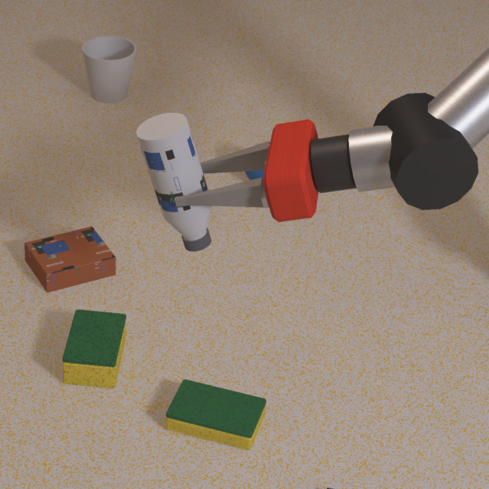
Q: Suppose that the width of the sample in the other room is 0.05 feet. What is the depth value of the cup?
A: 6.7 feet
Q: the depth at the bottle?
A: 4.8 feet
